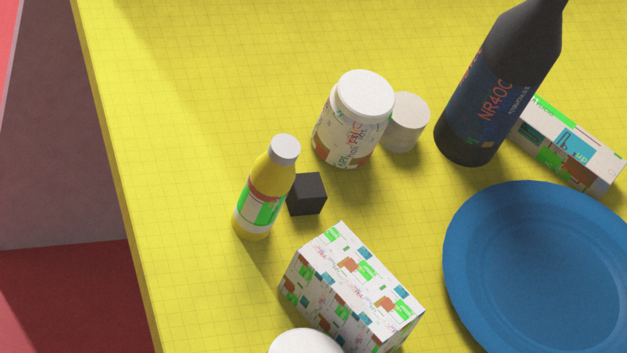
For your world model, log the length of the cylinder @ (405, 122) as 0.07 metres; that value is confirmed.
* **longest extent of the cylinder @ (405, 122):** 0.07 metres
